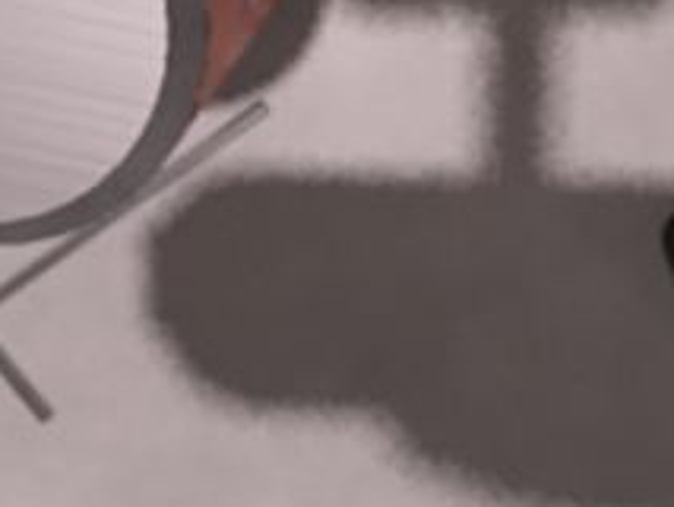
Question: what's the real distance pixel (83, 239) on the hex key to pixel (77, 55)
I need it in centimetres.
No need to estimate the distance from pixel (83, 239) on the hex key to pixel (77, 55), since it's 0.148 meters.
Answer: 14.8

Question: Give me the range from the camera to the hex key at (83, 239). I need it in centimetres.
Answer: 29.6

